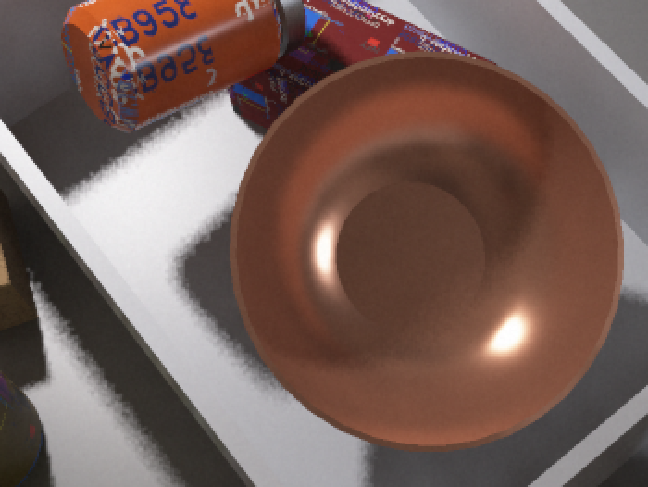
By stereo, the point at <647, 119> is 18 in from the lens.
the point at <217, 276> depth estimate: 21.2 in.
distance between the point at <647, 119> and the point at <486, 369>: 4.5 in.
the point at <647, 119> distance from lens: 18 in.
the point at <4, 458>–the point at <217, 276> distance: 4.6 in.
